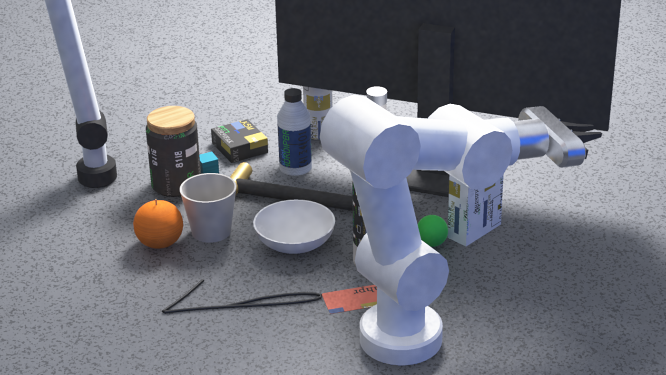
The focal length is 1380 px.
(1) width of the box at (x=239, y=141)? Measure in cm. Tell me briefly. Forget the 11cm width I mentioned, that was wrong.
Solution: About 9cm across.
